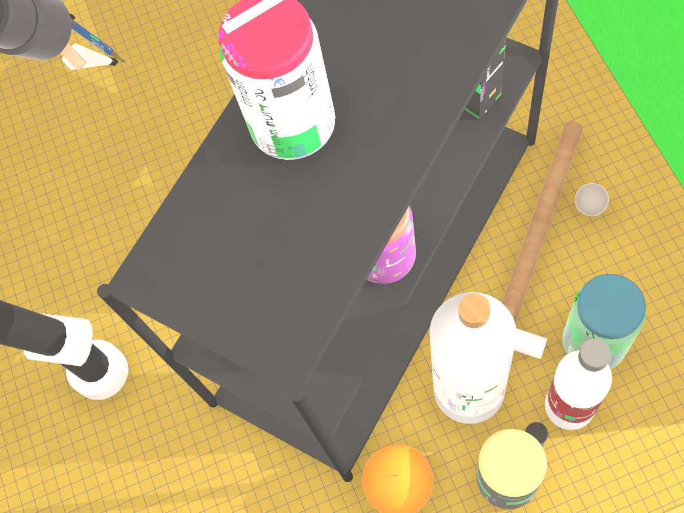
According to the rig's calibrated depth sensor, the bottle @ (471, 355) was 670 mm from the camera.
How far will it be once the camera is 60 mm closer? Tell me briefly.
That comes to 610 mm.
